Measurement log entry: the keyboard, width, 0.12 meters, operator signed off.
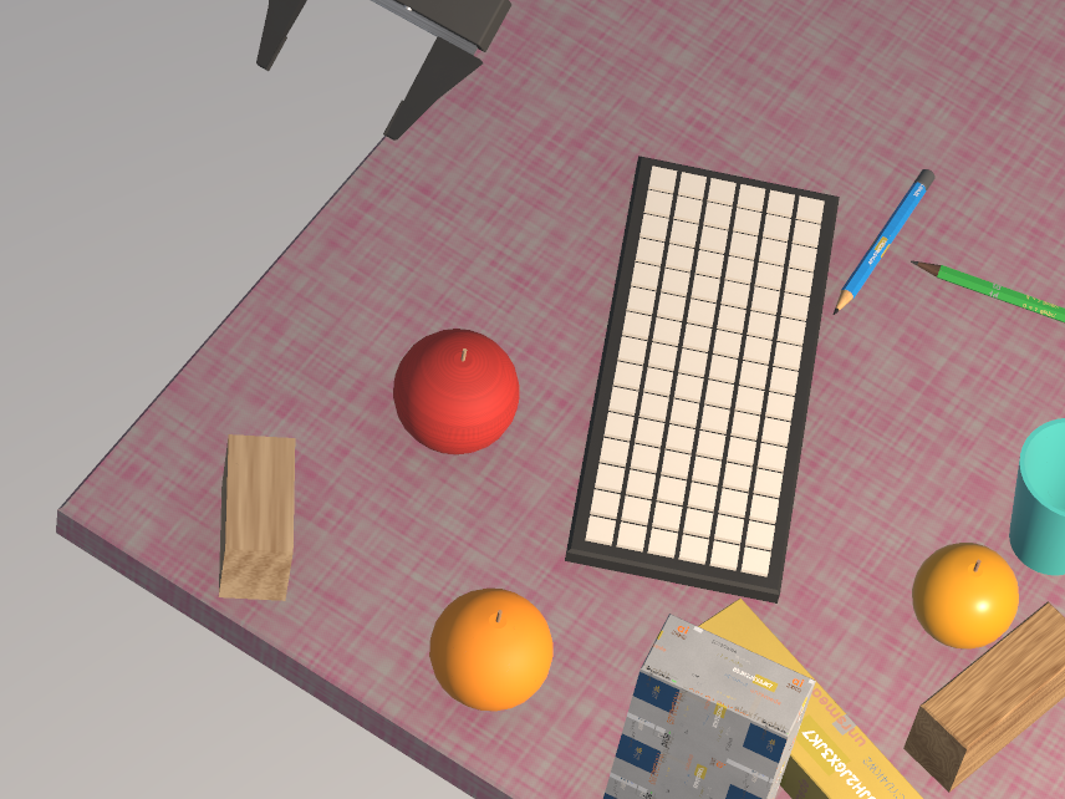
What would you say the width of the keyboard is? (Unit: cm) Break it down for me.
Actual size ≈ 12.0 cm (given)
Answer: 12.0 cm
